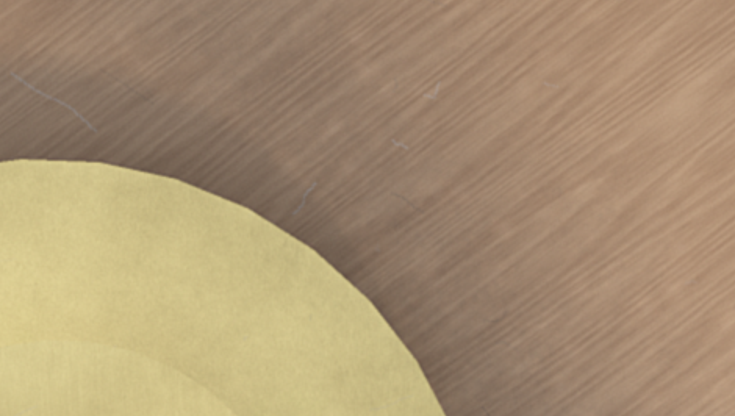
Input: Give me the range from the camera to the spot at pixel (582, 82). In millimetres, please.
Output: Roughly 288mm.
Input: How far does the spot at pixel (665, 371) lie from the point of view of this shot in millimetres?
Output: Roughly 290mm.
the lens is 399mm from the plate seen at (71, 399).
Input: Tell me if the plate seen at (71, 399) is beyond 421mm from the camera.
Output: No.
